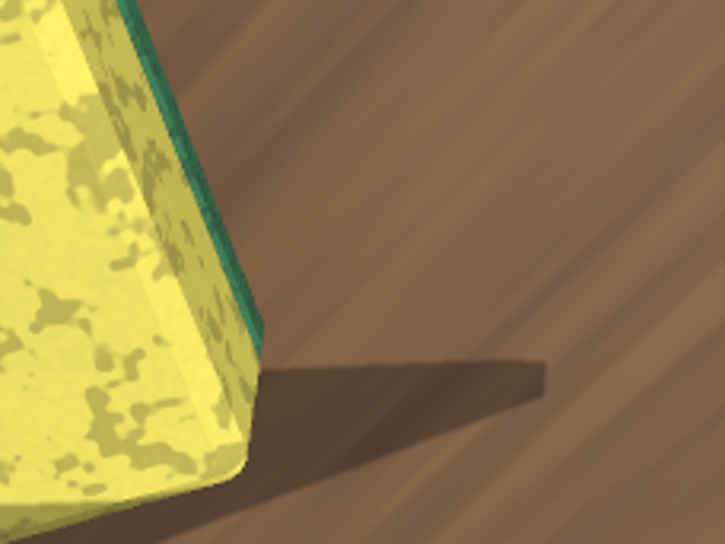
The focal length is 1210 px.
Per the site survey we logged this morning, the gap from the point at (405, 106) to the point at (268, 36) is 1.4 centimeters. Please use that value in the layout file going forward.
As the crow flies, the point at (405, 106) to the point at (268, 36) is 1.4 centimeters.
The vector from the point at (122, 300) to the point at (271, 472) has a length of 4.1 centimeters.
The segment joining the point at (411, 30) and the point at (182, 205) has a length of 2.6 centimeters.
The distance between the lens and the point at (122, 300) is 9.1 centimeters.
